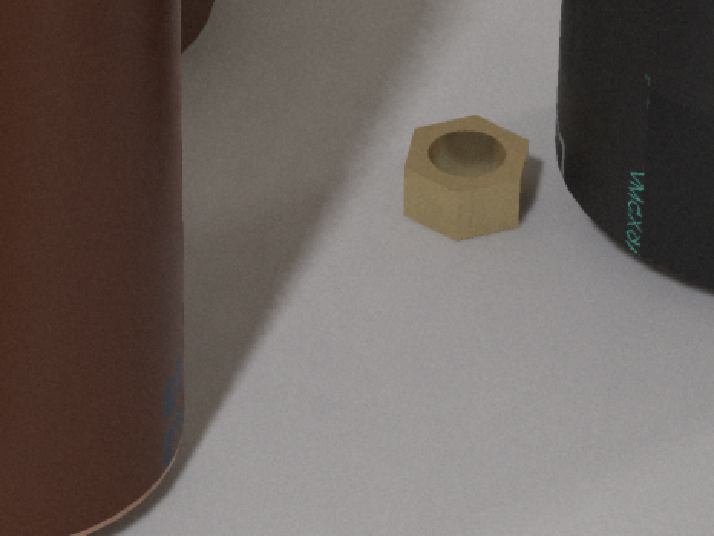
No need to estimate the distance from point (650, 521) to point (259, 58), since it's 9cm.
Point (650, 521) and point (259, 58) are 9cm apart.
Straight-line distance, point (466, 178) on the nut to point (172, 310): 5.6cm.
